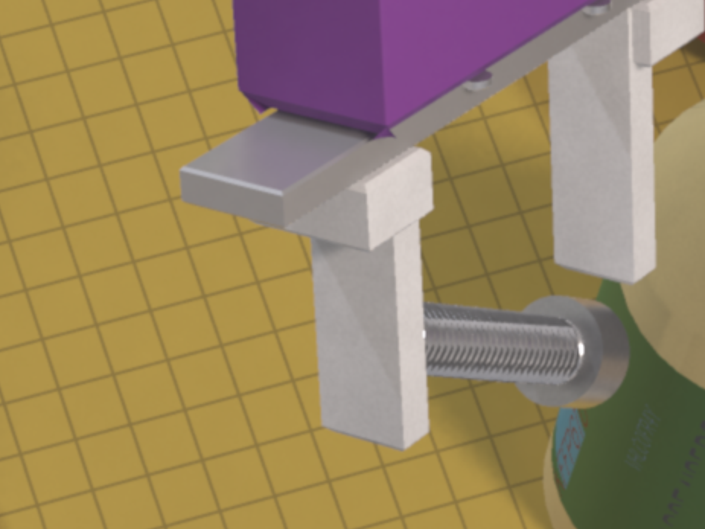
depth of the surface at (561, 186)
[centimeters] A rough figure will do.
71
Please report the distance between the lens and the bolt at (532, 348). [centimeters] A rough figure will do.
69
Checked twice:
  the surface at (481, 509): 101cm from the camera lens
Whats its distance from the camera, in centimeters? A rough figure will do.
101
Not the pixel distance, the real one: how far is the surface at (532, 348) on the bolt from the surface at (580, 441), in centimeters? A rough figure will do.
28
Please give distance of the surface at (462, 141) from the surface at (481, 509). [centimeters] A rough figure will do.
10
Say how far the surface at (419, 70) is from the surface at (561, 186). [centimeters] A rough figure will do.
9
